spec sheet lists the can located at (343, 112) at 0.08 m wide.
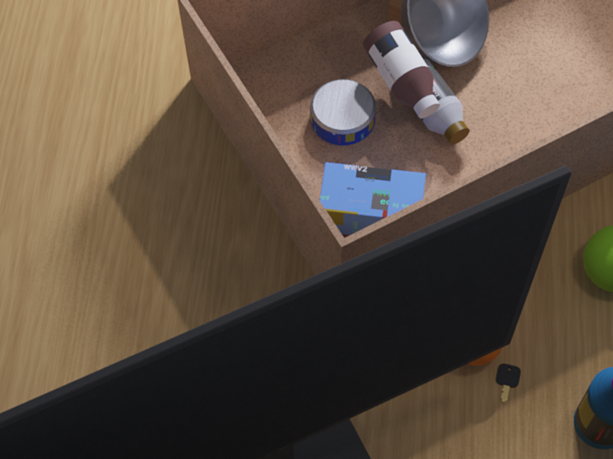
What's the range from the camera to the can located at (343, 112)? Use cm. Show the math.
Real size: about 8.0 cm (your figure)
Endpoints: (310, 112), (375, 112)
Size in the image = 375 - 310 = 65 px
Focal length: about 1160 px
Depth = focal length * real size / size in the image = 1160 * 8.0 / 65 = 142.8 cm
